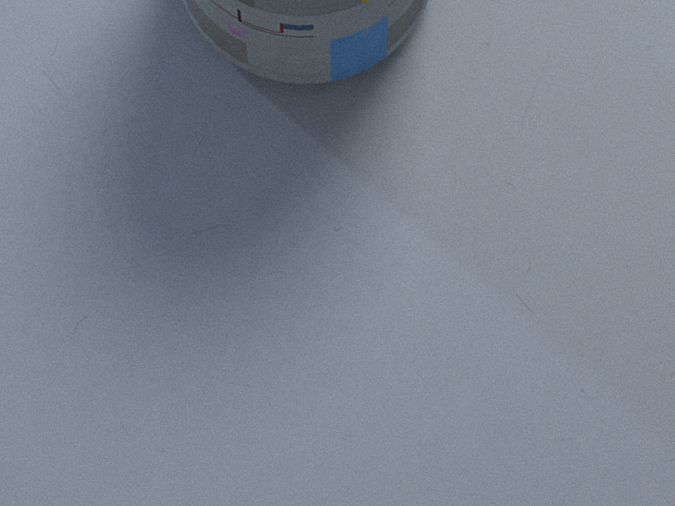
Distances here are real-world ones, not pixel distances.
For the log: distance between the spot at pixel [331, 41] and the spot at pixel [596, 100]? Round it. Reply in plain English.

It's about 0.1 metres.

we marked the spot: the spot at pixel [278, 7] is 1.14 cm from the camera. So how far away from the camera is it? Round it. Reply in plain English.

That 1.14 cm doesn't fit this picture. I'd estimate 1.14 metres.

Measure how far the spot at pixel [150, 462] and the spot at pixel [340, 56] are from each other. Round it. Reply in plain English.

Roughly 0.14 metres in a straight line.

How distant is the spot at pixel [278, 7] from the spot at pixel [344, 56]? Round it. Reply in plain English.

approx 0.06 metres

